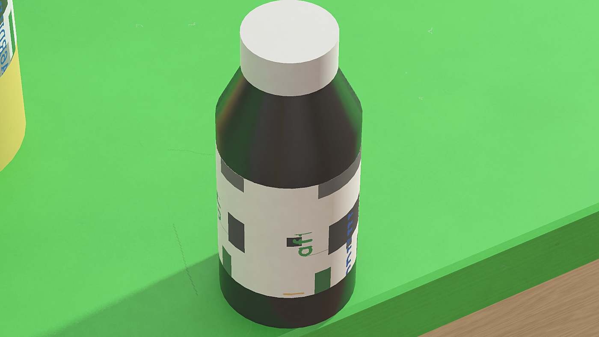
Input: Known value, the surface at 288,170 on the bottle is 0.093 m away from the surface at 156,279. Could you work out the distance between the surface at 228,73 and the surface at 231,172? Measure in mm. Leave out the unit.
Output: 145
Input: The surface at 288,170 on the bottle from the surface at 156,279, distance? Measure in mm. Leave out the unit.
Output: 93
